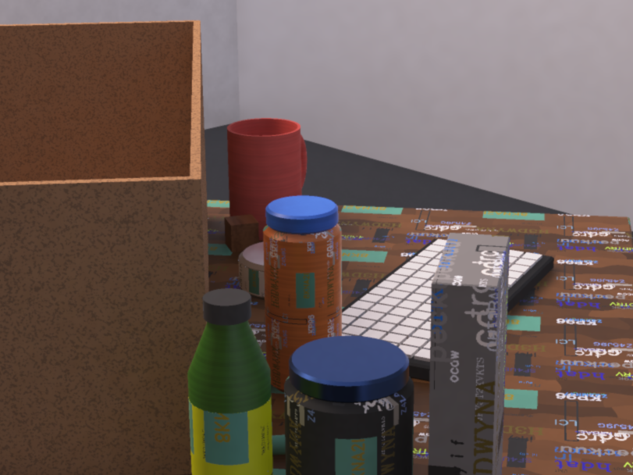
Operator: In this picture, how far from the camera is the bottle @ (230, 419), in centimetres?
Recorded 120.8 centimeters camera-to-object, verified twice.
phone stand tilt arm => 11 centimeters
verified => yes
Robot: 120.8 centimeters
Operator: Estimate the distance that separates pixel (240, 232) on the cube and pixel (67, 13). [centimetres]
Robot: Approx. 511 centimeters
